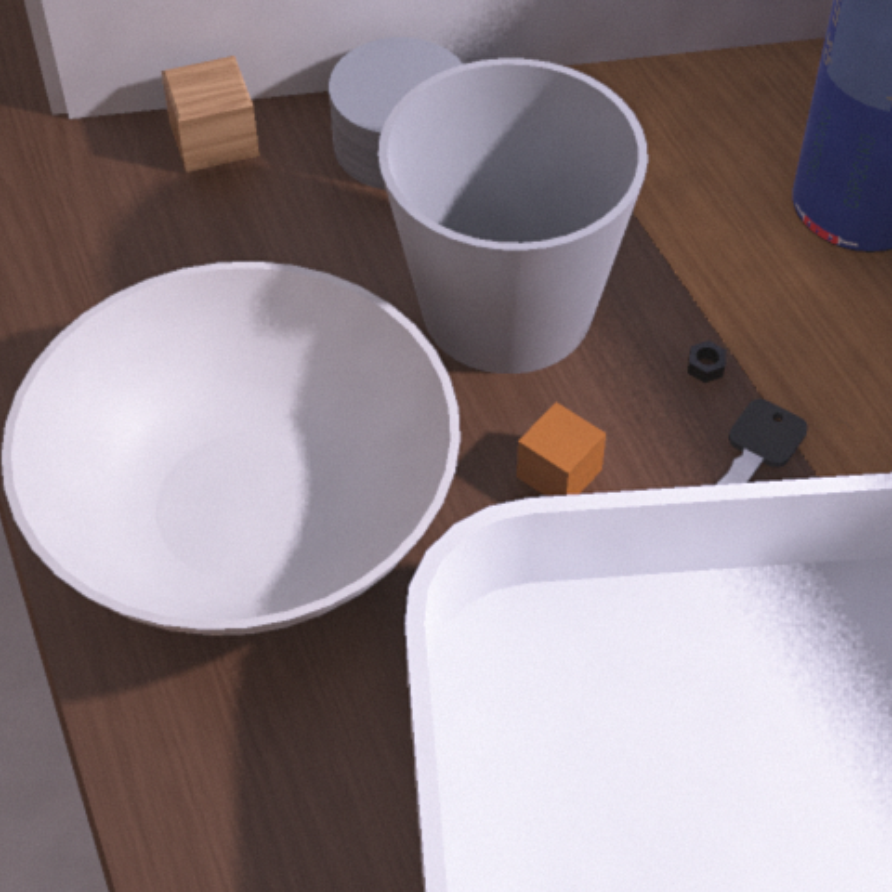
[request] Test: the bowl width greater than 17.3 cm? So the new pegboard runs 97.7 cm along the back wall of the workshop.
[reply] no
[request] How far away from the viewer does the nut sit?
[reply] ~64.9 cm
